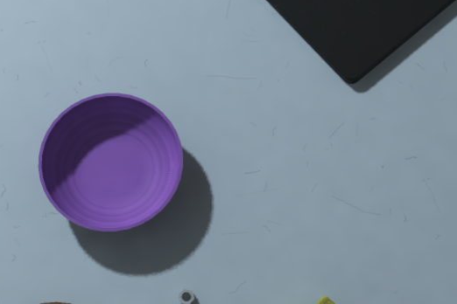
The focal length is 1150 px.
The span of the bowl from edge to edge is 0.13 metres.
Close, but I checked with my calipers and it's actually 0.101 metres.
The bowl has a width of 0.101 metres.
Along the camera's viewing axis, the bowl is 0.834 metres out.
